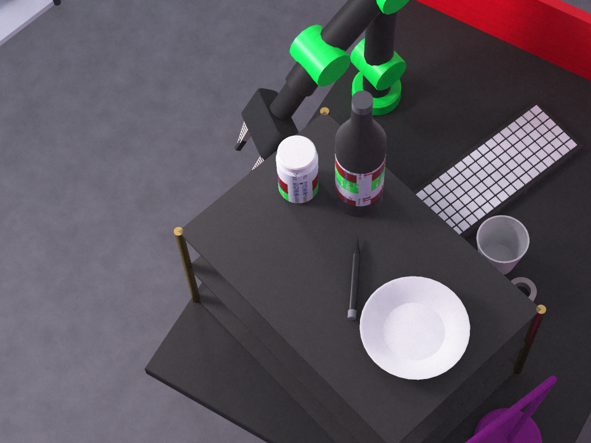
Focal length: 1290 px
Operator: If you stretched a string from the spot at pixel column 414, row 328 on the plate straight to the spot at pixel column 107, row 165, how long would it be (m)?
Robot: ~1.41 metres
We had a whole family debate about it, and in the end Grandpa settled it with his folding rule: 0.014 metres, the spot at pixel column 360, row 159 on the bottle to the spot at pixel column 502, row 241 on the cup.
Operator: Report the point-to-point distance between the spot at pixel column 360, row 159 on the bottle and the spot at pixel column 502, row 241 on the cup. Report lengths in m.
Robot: About 0.54 metres, going by the photo. Is 0.014 metres a typo?
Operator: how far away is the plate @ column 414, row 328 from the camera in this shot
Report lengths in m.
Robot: Maybe 1.96 metres.
